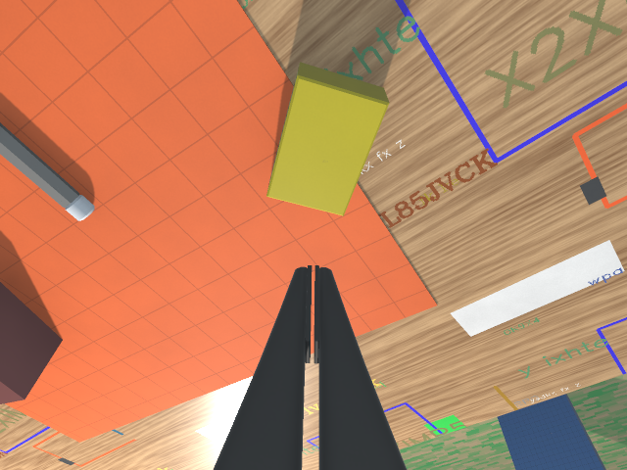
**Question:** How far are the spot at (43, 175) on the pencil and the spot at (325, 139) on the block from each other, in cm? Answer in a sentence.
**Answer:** The distance is about 12.8 cm.

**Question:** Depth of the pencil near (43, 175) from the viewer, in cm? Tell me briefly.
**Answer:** Roughly 18.2 cm from the viewpoint.

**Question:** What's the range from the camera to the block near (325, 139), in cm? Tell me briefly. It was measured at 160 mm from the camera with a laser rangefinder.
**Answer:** Based on your figure, 16 cm.

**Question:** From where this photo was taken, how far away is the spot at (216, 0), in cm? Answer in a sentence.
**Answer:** The depth is 14.9 cm.

